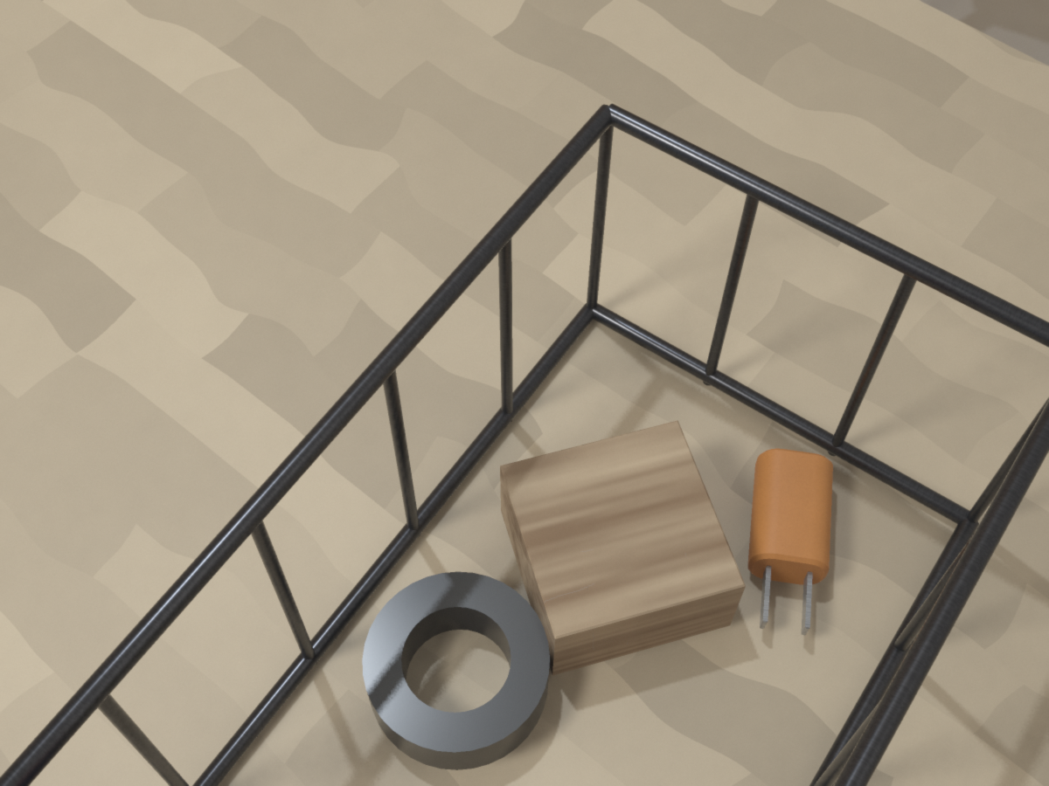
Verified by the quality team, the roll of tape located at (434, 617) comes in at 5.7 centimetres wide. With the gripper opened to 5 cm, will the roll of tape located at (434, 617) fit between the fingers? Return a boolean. False
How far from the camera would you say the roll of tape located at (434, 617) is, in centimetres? The depth is 40.7 cm.
